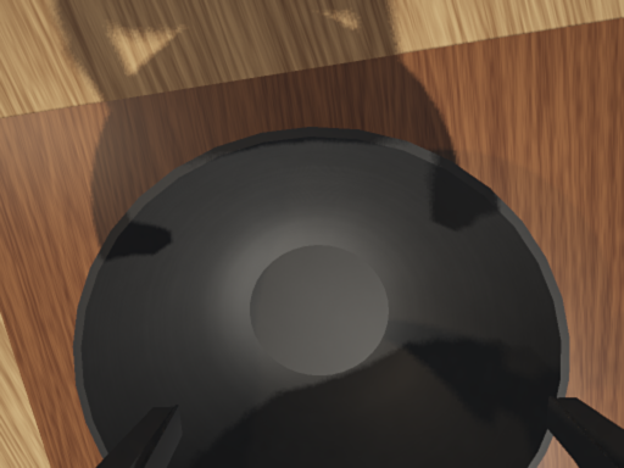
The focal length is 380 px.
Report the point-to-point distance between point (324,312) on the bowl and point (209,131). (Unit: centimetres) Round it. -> approximately 11 cm
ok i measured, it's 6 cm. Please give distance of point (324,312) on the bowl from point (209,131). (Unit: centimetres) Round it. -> 6 cm
